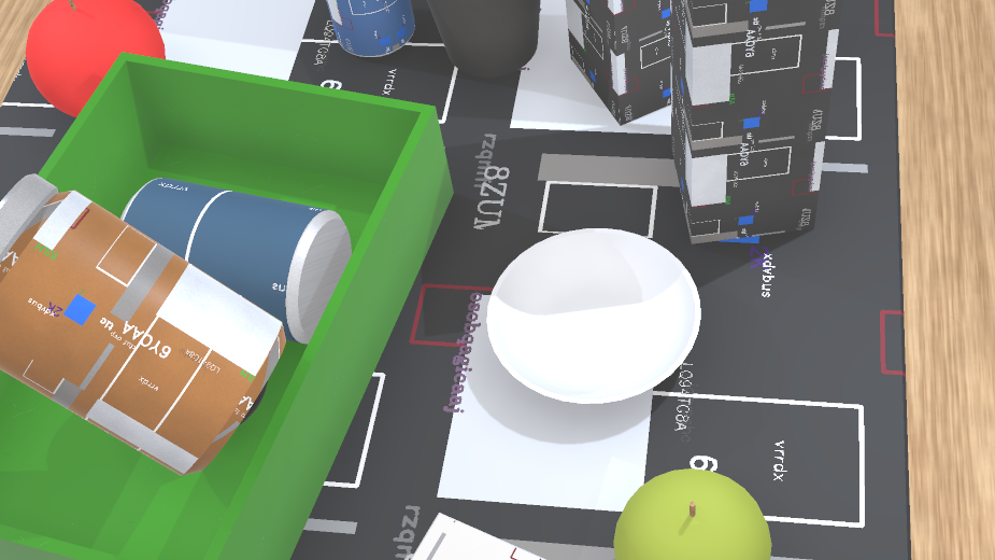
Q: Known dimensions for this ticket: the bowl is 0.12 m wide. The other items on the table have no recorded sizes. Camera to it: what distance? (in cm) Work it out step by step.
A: Real span = 12.0 cm (given)
Edge pixels: (487, 316), (700, 316)
Apparent span = 700 − 487 = 213 px
Focal length ≈ 1340 px
Depth = focal length × real span / apparent span = 1340 × 12.0 / 213 = 75.5 cm
